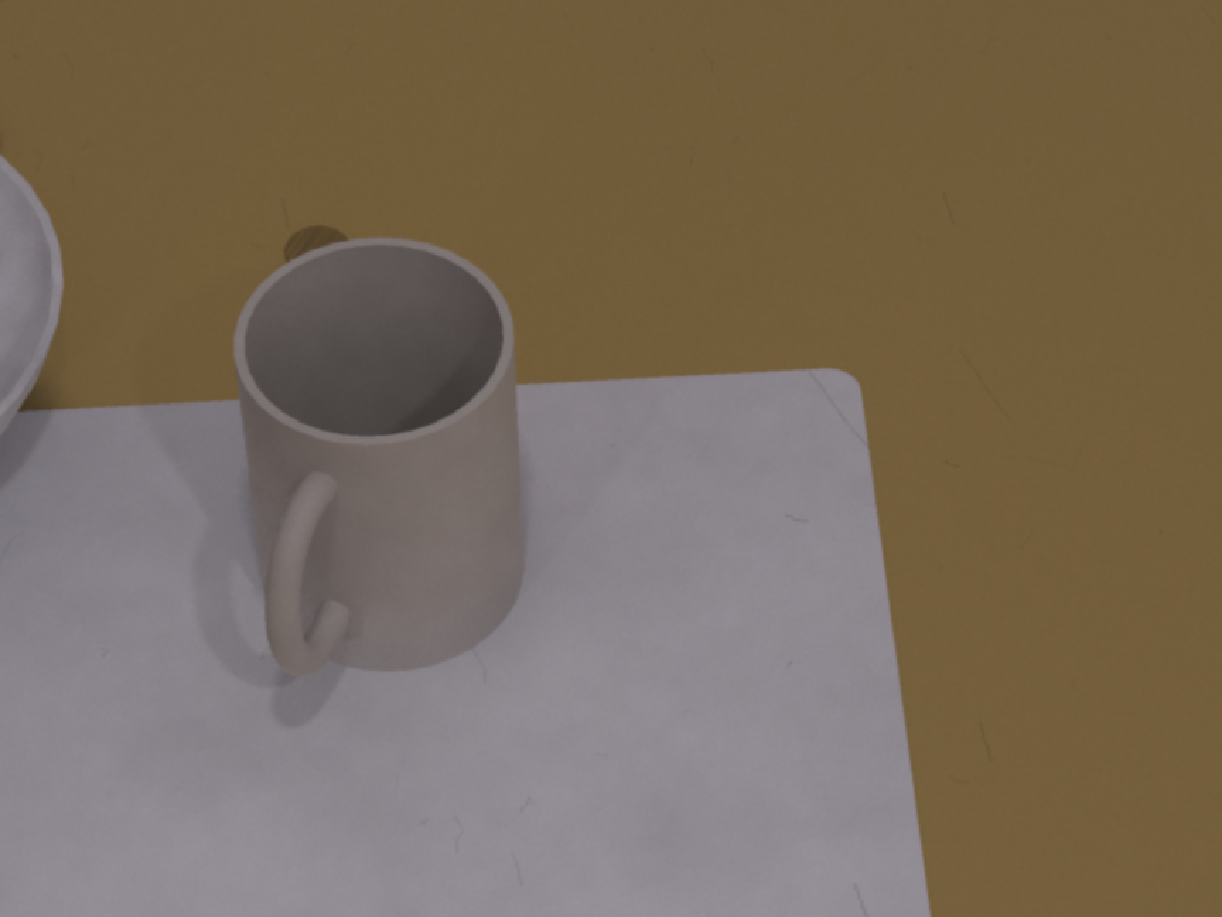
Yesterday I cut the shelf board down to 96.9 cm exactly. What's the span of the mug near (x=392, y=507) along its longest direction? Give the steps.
Depth: about 118.7 cm
Edges: (366, 238), (397, 670)
Span in the image = sqrt((397 - 366)^2 + (670 - 238)^2) = 433 px
Focal length: about 4070 px
Physical span = depth * span in the image / focal length = 118.7 * 433 / 4070 = 12.6 cm
